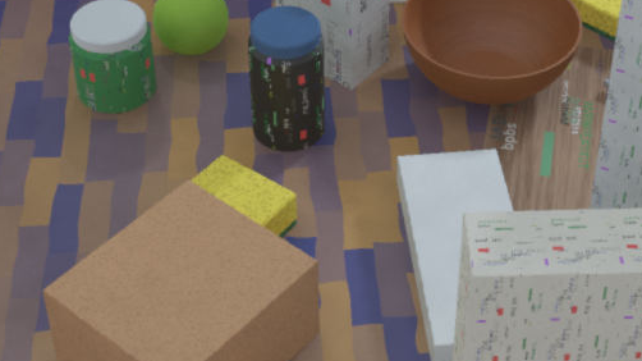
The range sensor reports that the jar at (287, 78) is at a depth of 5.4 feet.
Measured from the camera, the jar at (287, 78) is 5.4 feet away.
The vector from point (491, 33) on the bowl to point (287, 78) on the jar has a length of 1.2 feet.
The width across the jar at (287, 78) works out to 0.3 feet.
